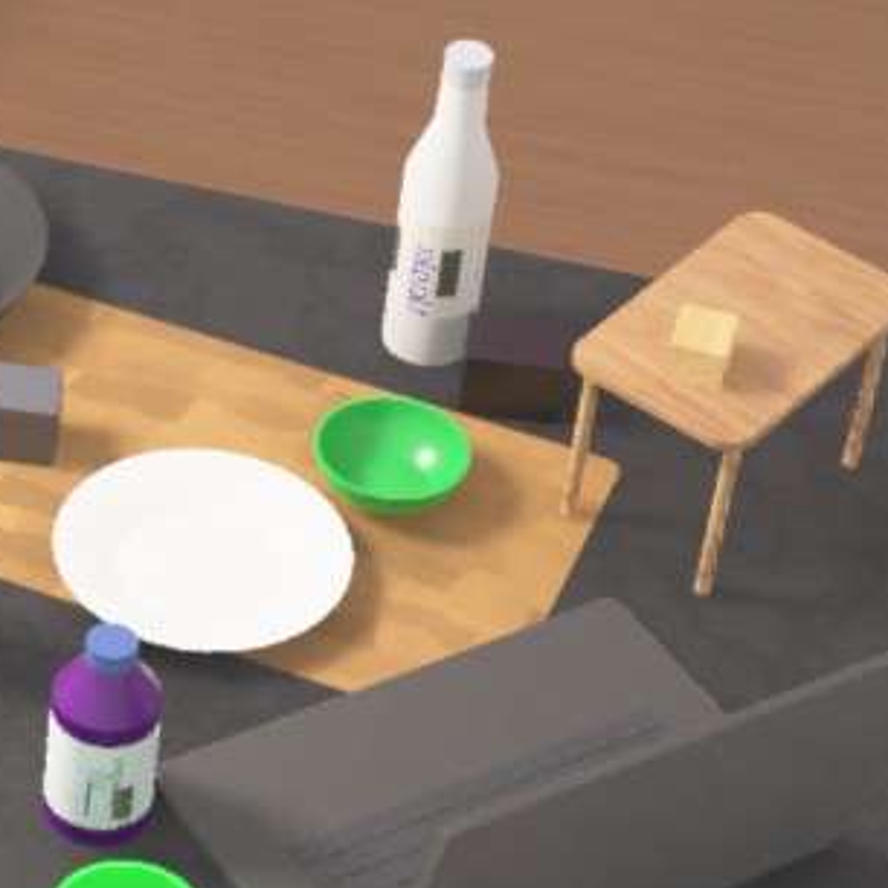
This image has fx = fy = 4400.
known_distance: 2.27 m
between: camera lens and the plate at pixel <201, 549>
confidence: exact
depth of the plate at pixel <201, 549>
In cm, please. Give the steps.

Depth = 227.0 cm (given)
So the depth is 227.0 cm.
